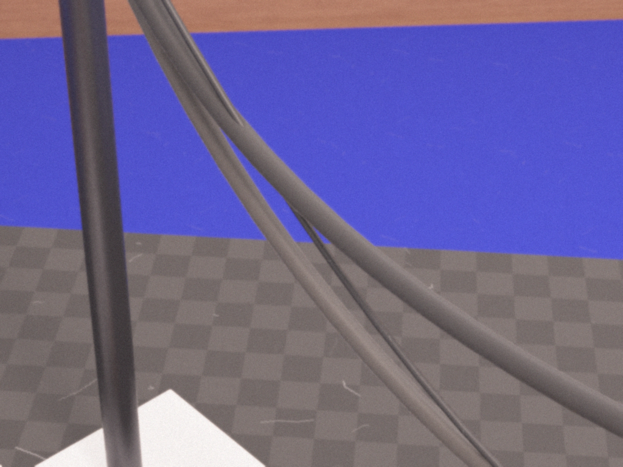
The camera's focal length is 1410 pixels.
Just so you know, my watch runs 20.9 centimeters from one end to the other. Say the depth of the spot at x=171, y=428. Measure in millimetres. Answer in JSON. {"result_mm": 775}
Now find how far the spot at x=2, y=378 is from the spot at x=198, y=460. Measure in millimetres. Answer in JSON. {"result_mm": 146}
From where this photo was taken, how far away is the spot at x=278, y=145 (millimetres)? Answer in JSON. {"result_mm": 2779}
